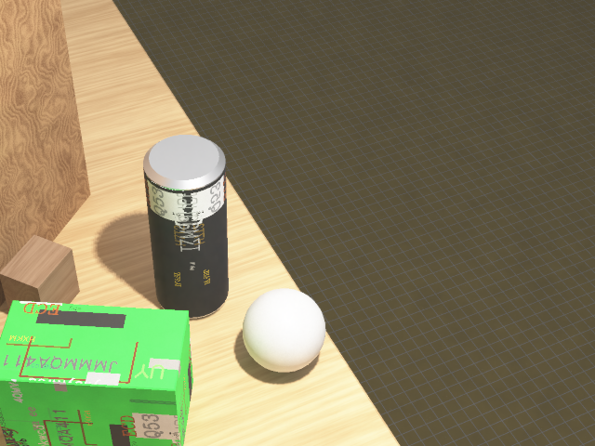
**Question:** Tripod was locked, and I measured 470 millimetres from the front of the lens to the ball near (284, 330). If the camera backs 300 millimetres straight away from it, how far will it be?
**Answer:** It works out to 770 millimetres.

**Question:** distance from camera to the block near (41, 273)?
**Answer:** That's 495 millimetres.

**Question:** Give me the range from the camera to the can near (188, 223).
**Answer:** 468 millimetres.

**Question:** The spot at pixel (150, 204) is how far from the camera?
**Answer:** That's 471 millimetres.

